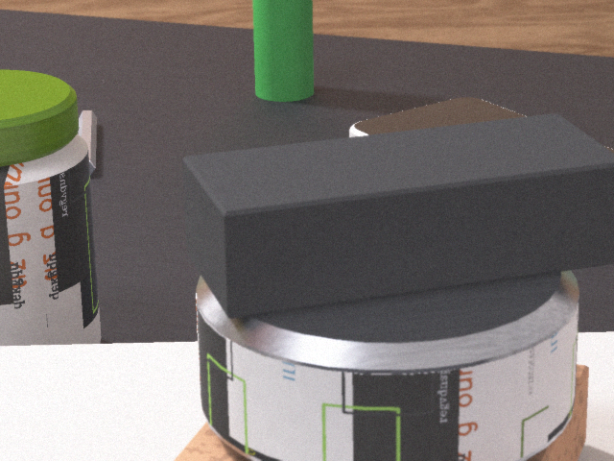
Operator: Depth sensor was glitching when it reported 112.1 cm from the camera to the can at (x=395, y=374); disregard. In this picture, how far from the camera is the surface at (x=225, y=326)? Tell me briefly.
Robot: That's 37.4 cm.
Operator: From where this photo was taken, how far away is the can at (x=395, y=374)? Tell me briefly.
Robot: 35.6 cm from the camera.
